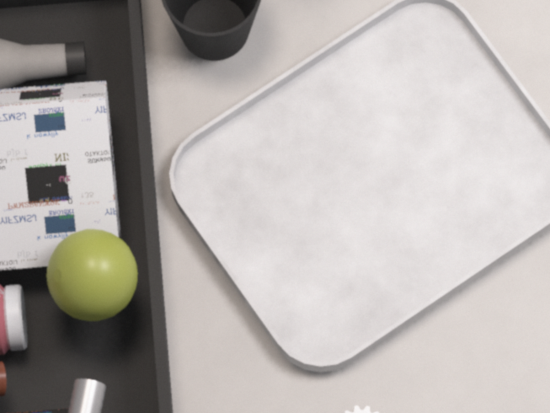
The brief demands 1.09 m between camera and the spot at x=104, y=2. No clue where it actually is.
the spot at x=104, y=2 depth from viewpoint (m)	2.78
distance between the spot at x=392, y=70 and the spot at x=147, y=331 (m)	0.33
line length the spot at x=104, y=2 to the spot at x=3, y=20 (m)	0.09
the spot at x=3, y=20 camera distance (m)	2.77
